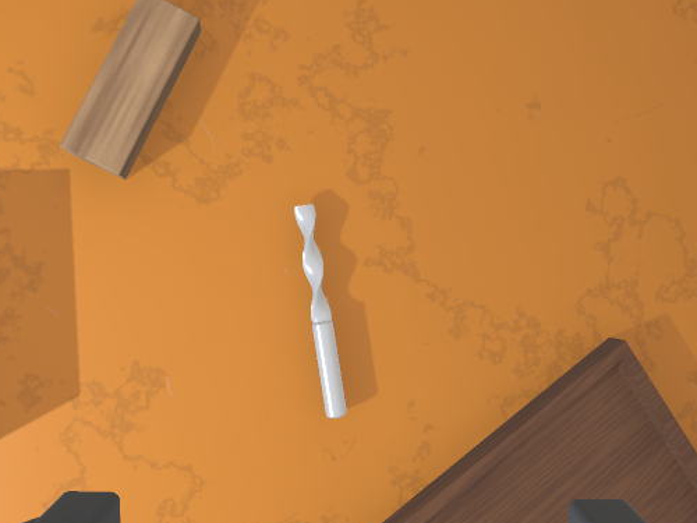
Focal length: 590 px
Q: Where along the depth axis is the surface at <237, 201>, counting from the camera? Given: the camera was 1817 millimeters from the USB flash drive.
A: It's about 296 millimeters away.
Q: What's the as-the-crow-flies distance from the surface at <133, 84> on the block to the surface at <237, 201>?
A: Roughly 72 millimeters.
